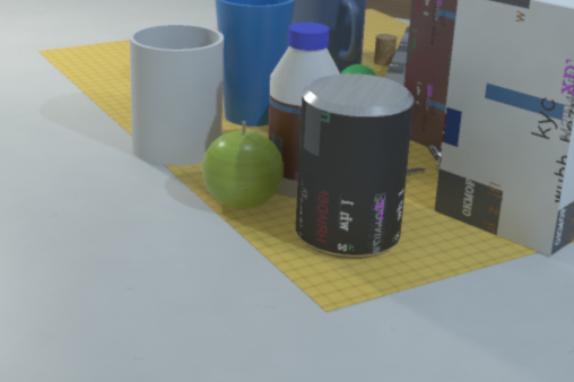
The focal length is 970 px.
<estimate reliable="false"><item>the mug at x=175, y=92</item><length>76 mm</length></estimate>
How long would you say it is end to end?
around 123 mm
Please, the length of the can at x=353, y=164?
around 125 mm
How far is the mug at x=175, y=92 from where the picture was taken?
around 774 mm
